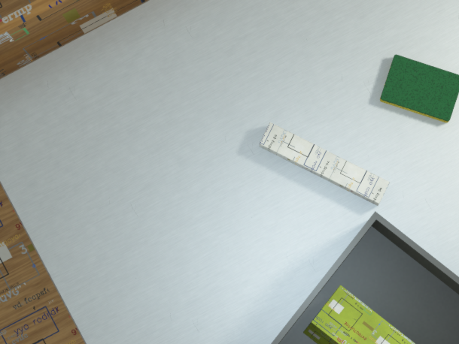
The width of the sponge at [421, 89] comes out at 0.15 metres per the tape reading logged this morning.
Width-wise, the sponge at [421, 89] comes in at 0.15 metres.
